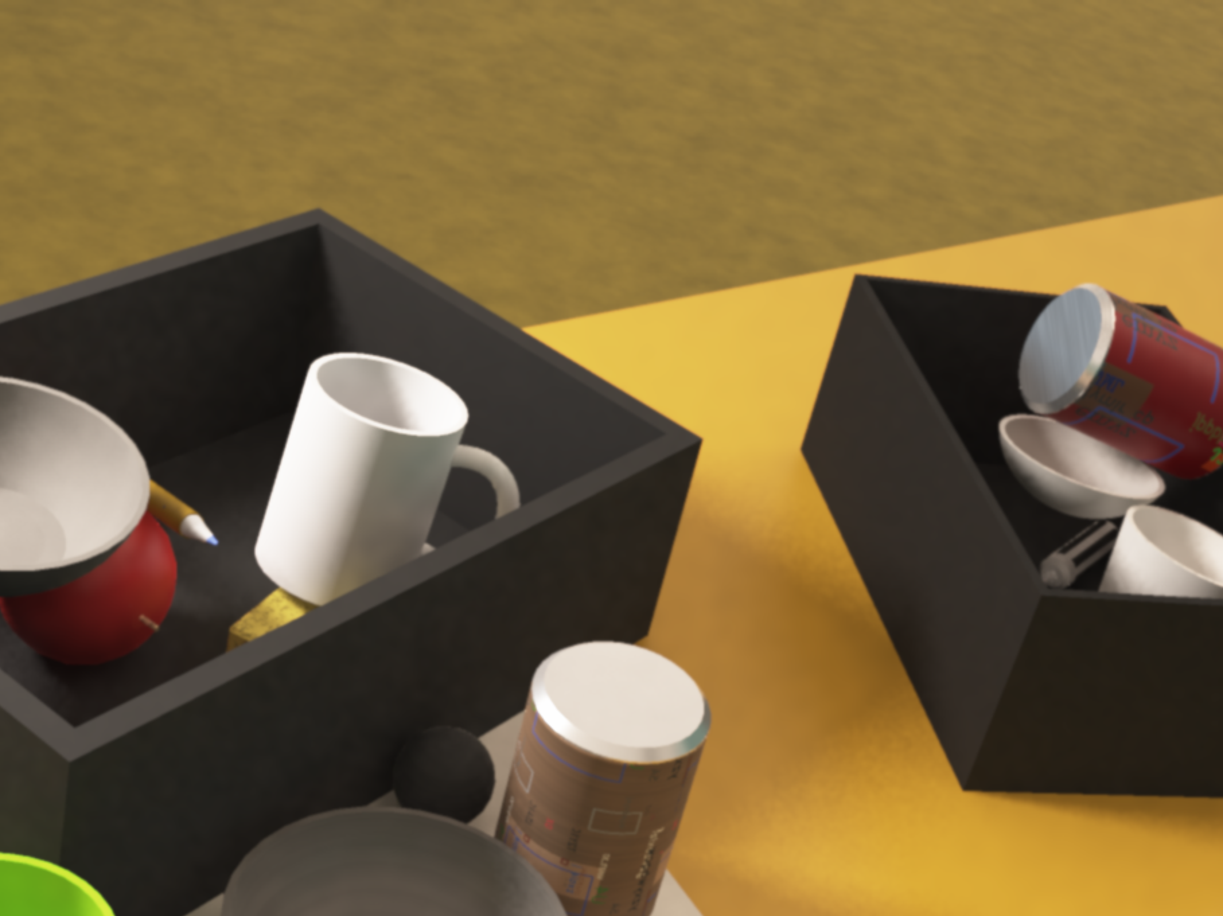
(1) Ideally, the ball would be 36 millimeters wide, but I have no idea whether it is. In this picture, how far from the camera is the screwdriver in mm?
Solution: 1207 millimeters.
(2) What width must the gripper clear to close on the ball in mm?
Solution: 43 millimeters.
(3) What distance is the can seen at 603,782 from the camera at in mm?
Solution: 843 millimeters.
